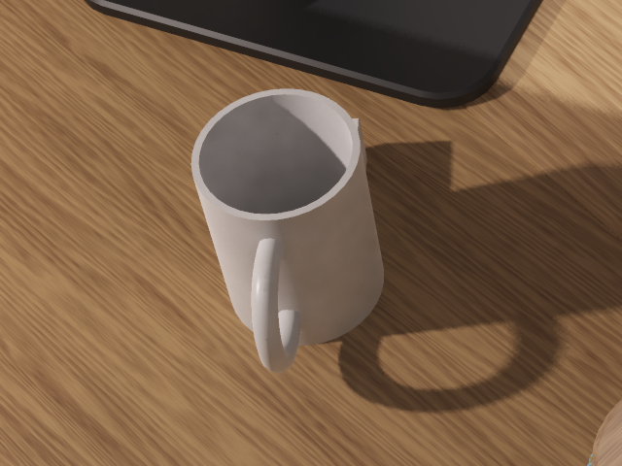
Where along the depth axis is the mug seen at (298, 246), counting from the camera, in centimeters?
It's about 67.8 cm away.
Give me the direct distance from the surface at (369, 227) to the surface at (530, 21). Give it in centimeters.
approx 16.5 cm
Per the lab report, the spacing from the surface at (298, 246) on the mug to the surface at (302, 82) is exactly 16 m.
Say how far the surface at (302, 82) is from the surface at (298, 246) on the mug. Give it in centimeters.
That 16 m doesn't fit this picture. I'd estimate 16 cm.
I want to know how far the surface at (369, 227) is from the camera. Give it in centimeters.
It's 70.7 cm away.
